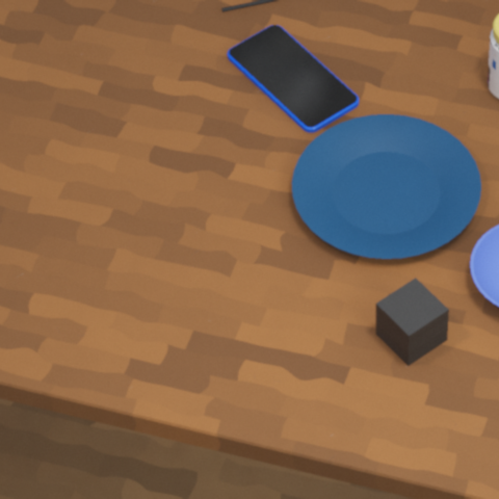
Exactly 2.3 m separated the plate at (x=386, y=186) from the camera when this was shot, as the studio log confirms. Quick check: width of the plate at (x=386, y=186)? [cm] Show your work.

Distance = 230.0 cm (your figure)
Edge pixels: (292, 186), (480, 186)
Apparent size = 480 - 292 = 188 px
Focal length ≈ 2170 px
True size = distance × apparent size / focal length = 230.0 × 188 / 2170 = 19.9 cm
